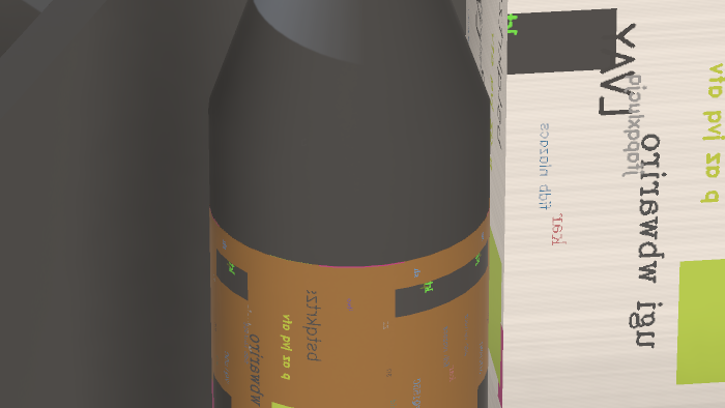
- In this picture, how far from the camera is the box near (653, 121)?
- 1240 mm.
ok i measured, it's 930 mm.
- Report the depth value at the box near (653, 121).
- 930 mm.
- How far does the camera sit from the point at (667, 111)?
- 929 mm.
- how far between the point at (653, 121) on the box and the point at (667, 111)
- 3 mm.
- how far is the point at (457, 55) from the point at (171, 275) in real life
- 70 mm.
